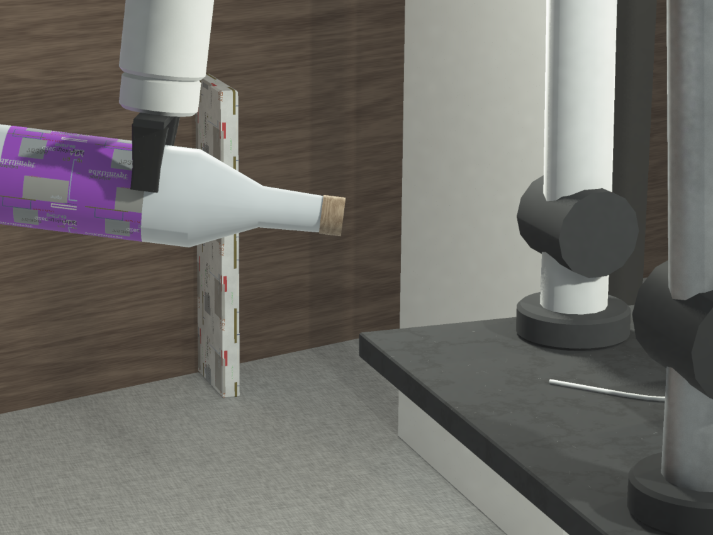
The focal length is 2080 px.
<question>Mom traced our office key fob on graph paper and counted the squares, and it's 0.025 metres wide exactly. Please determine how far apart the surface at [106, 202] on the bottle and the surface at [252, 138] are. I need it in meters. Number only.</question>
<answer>3.4</answer>
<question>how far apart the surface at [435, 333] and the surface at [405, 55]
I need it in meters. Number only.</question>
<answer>2.1</answer>
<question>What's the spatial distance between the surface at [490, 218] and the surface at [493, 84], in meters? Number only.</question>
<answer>0.3</answer>
